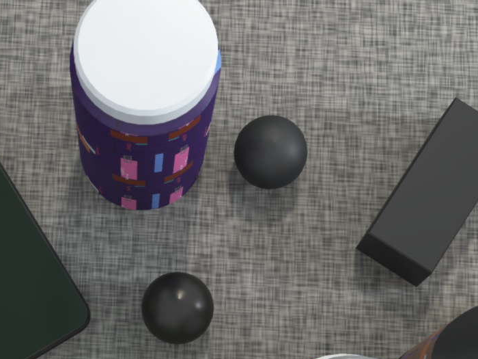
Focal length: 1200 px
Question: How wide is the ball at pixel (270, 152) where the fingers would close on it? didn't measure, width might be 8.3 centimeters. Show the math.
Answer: Distance from the camera ≈ 64.3 cm
Endpoints: (244, 126), (296, 177)
Apparent span = √((296 − 244)² + (177 − 126)²) = 73 px
Actual span = distance from the camera × apparent span ÷ focal length = 64.3 × 73 ÷ 1200 = 3.9 cm
